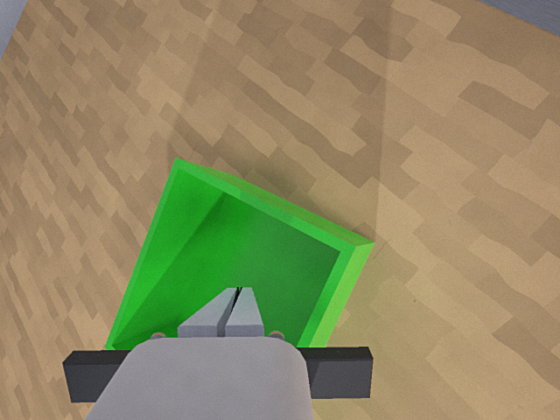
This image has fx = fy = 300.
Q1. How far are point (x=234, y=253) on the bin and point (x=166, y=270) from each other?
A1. 0.043 m.

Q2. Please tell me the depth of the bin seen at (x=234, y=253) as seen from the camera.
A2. 0.199 m.

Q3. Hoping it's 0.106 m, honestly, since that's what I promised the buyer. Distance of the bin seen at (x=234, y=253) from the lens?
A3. 0.199 m.

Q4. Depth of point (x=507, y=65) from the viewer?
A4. 0.143 m.

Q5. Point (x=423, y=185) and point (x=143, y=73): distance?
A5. 0.238 m.

